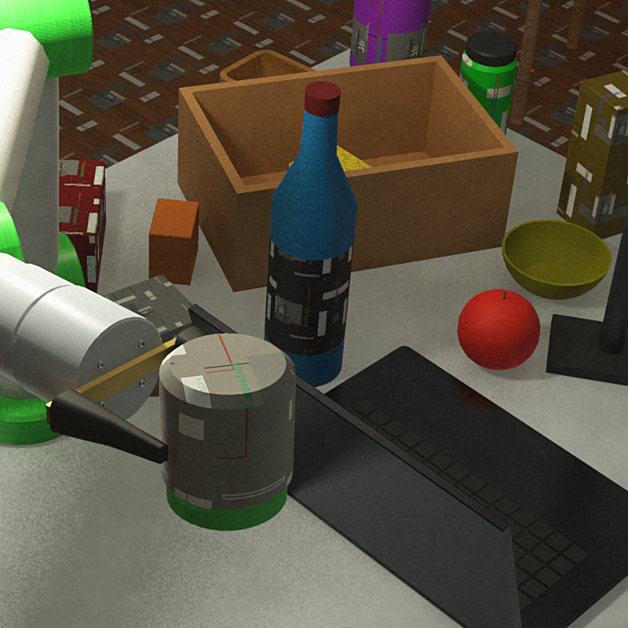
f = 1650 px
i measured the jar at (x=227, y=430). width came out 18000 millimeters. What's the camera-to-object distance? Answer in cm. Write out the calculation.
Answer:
18000 millimeters can't be right, so I'll go by the picture.
Actual span ≈ 7.7 cm
Opposite edges: (160, 432), (293, 432)
Apparent span = 293 - 160 = 133 px
Distance from the camera = focal length × actual span / apparent span = 1650 × 7.7 / 133 = 95.5 cm
